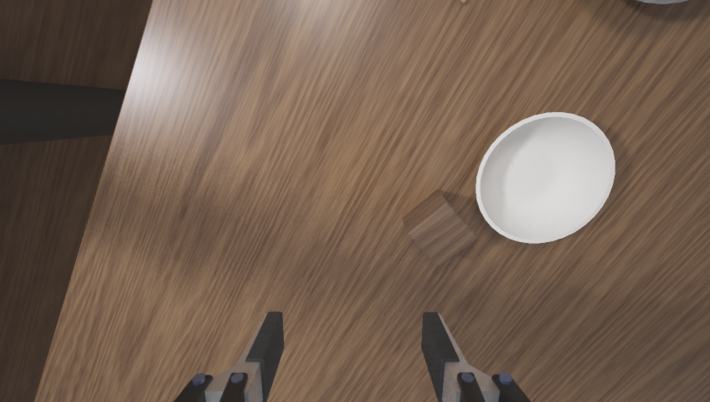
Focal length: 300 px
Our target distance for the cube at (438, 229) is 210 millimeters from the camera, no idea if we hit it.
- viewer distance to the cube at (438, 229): 221 millimeters
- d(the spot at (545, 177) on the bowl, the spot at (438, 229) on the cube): 100 millimeters
